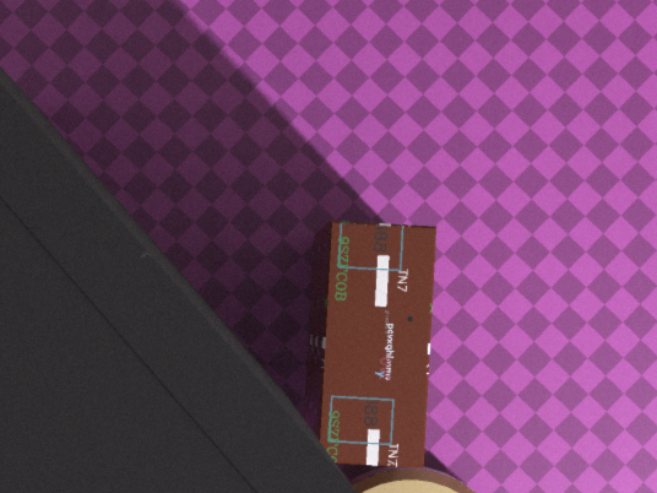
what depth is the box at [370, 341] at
Measured from the camera, the box at [370, 341] is 0.814 meters away.
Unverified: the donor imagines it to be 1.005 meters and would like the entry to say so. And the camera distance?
Along the camera's viewing axis, the box at [370, 341] is 0.814 meters out.
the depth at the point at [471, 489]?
Along the camera's viewing axis, the point at [471, 489] is 0.943 meters out.
